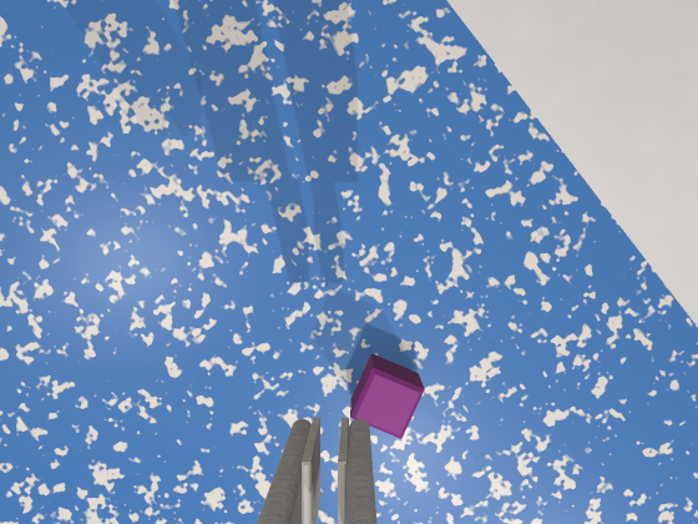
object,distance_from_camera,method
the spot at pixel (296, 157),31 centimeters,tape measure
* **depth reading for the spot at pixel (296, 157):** 31 centimeters
